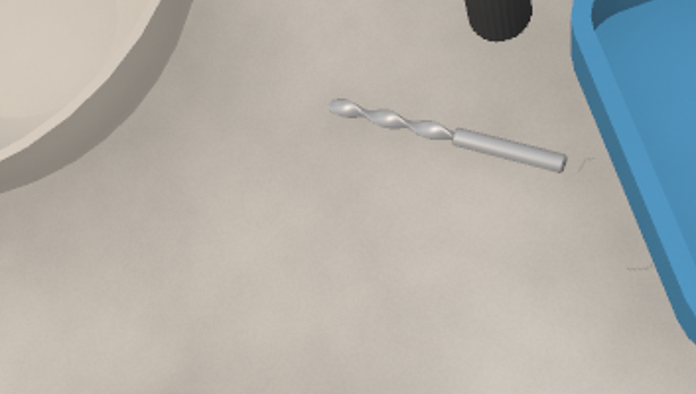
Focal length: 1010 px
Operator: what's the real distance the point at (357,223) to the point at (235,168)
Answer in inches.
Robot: 1.7 in
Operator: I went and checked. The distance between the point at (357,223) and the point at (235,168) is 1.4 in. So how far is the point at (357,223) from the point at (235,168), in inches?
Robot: 1.4 in
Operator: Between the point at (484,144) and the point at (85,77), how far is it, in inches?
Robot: 4.3 in
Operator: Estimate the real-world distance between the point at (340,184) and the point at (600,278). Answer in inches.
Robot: 2.5 in
